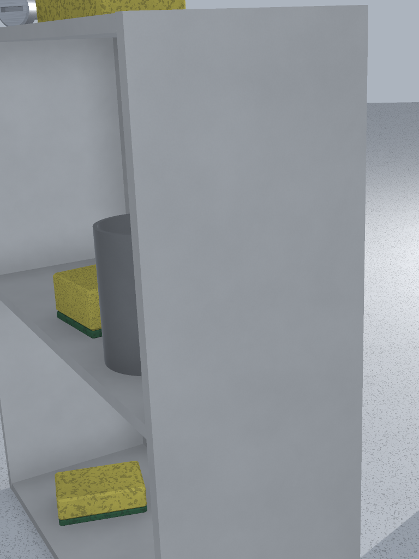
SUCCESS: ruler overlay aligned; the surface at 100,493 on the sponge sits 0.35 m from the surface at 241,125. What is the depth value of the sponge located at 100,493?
~0.587 m.
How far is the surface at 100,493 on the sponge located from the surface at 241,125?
0.35 m.
